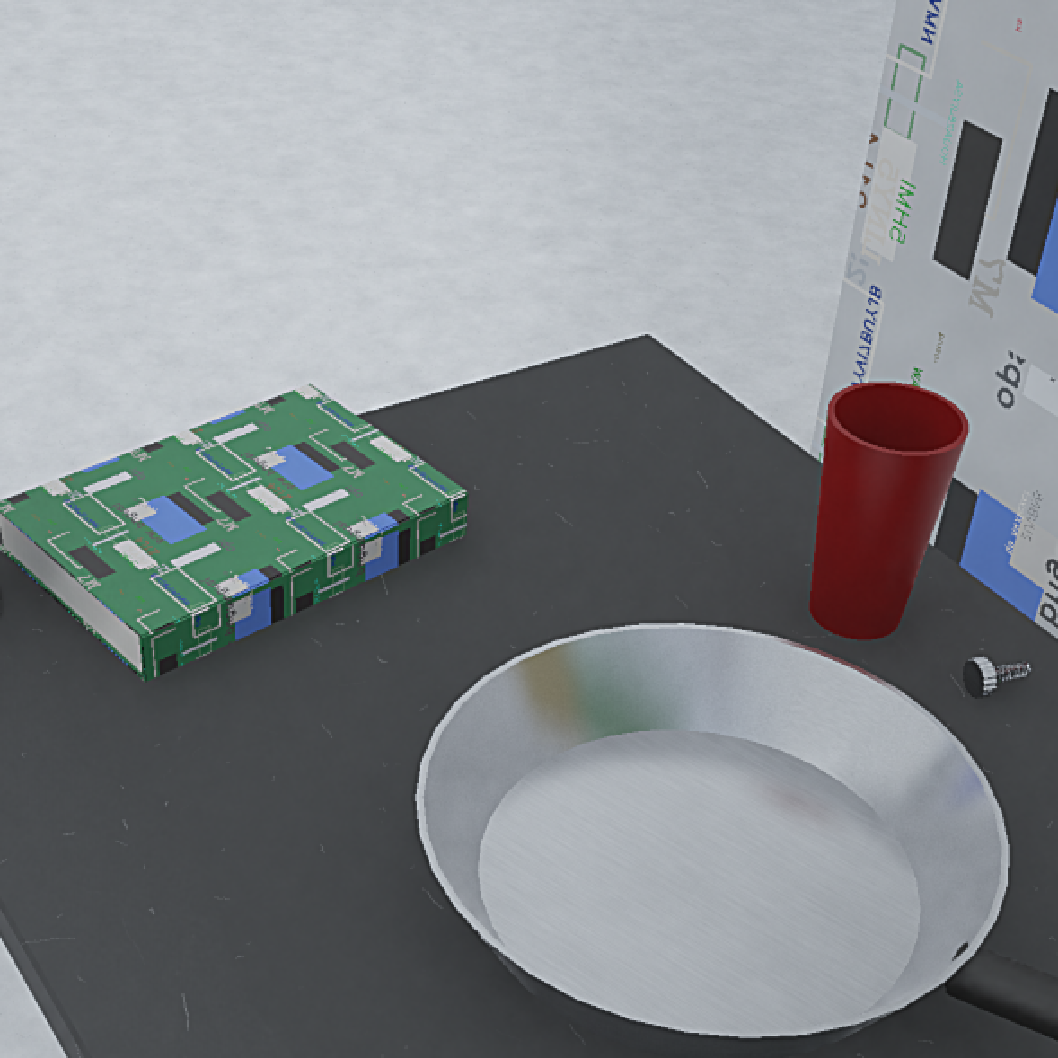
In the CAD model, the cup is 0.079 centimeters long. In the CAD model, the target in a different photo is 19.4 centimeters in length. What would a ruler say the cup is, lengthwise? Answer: I think there's been a mix-up: it looks like 12.4 centimeters, not 0.079 centimeters.
